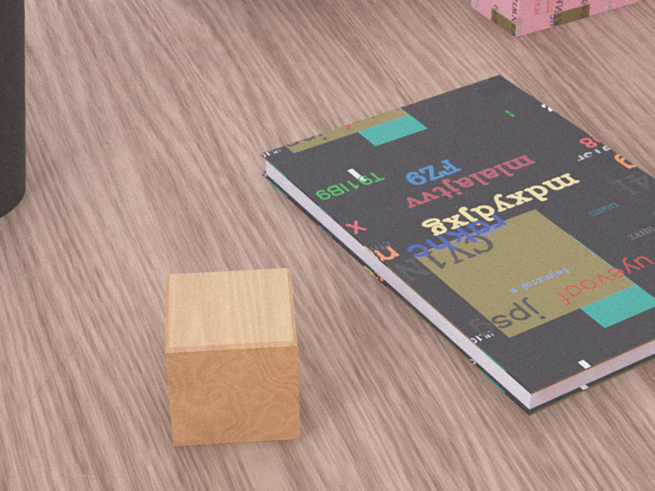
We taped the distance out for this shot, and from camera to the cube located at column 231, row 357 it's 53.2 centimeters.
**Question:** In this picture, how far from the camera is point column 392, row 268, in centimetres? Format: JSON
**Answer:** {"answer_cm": 62.2}

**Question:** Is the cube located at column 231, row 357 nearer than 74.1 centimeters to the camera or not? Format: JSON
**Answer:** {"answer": true}

